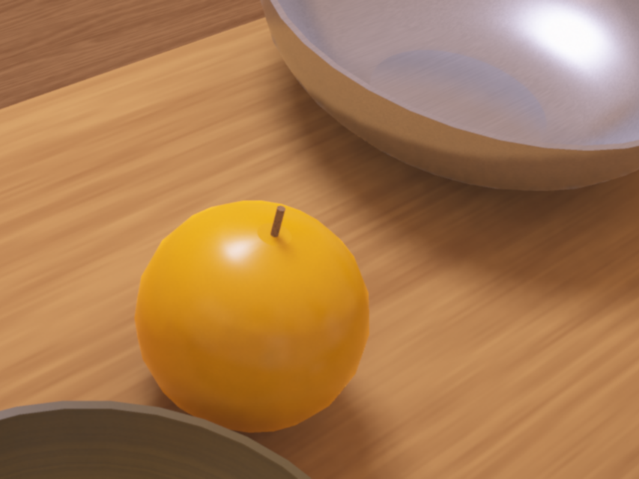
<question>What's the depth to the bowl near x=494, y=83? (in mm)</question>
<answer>643 mm</answer>
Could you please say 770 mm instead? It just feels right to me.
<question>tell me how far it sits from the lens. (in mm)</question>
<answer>643 mm</answer>
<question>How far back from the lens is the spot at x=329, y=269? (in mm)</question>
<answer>429 mm</answer>
